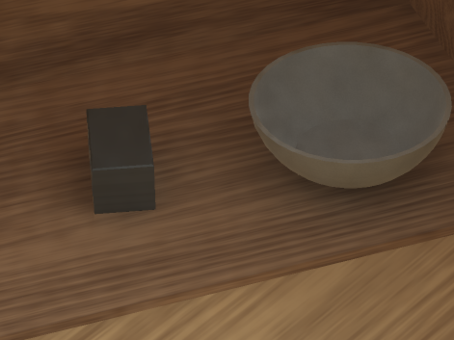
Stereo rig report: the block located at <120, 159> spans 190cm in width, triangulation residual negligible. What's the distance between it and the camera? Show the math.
190cm can't be right, so I'll go by the picture.
True span ≈ 3.4 cm
Opposite edges: (90, 161), (153, 157)
Span in pixels = sqrt((153 - 90)^2 + (161 - 157)^2) = 63 px
Focal length ≈ 2140 px
Distance = focal length * true span / span in pixels = 2140 * 3.4 / 63 = 115.5 cm
